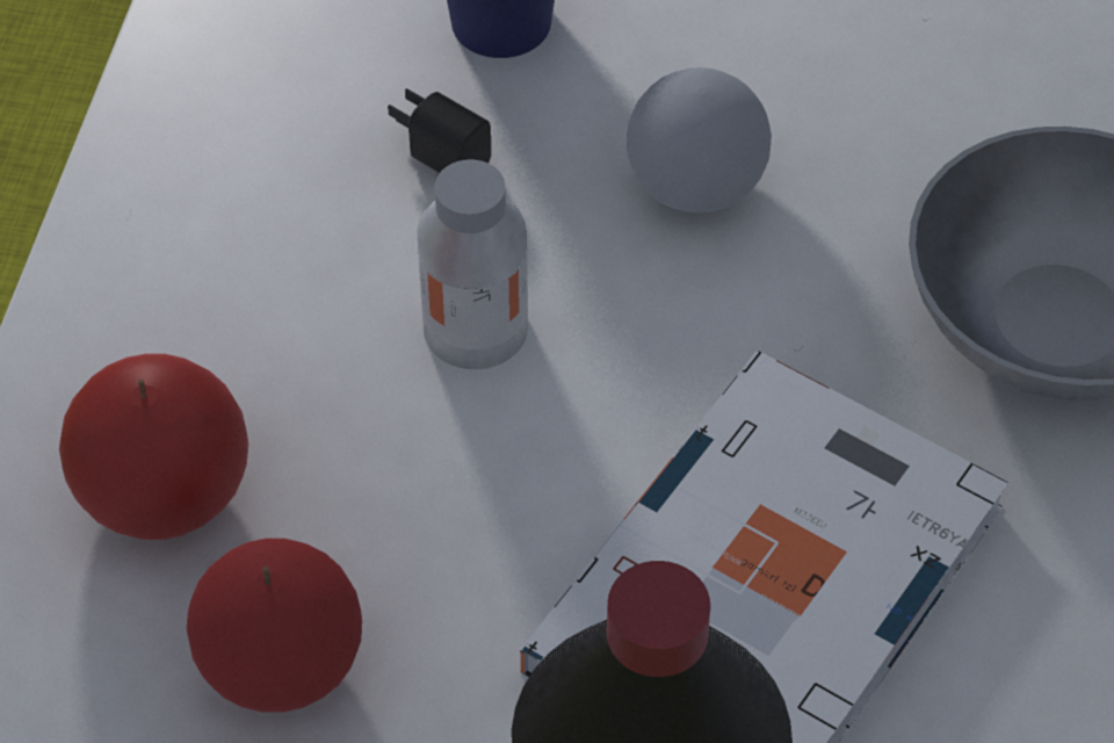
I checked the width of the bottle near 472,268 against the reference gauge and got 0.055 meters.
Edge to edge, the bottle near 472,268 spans 0.055 meters.
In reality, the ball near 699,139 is 0.078 meters wide.
